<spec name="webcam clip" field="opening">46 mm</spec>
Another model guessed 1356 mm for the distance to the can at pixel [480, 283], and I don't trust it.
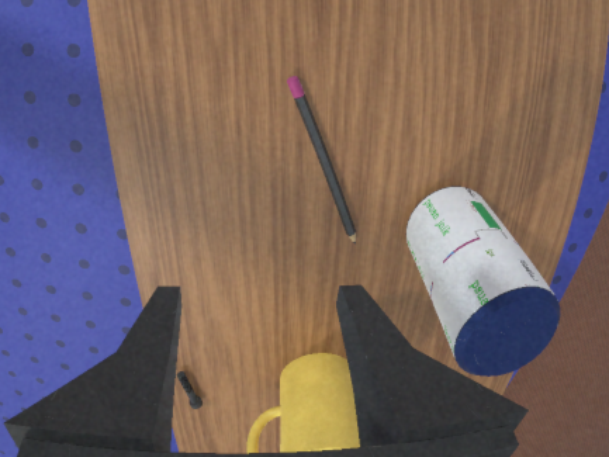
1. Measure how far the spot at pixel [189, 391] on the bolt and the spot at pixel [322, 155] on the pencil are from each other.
255 mm
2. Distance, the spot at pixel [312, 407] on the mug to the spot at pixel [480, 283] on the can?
180 mm
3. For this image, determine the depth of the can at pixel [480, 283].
237 mm
